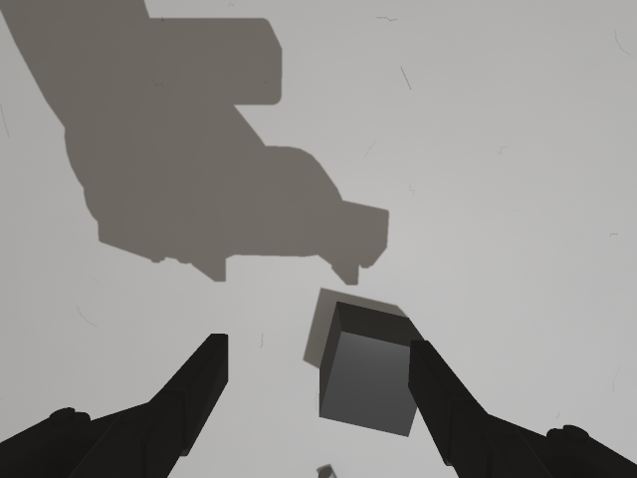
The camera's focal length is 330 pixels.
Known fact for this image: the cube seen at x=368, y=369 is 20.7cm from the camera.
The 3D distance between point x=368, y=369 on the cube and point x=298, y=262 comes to 9.3cm.
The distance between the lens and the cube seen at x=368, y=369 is 20.7cm.
